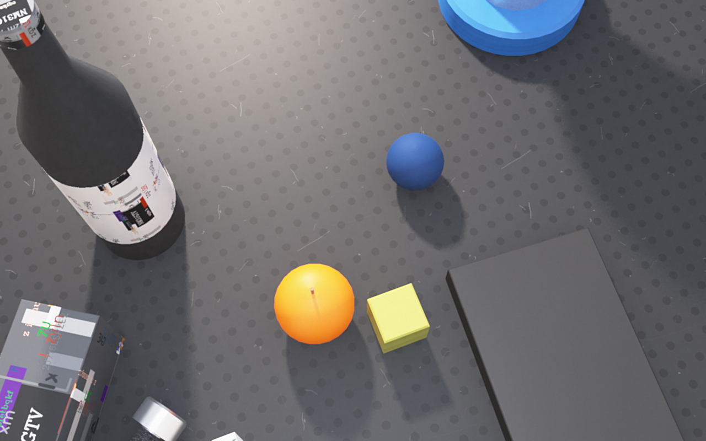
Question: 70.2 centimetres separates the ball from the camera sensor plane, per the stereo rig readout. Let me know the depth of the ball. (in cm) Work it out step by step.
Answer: Depth ≈ 70.2 cm (given)
There's nothing to calculate: the depth is 70.2 cm.
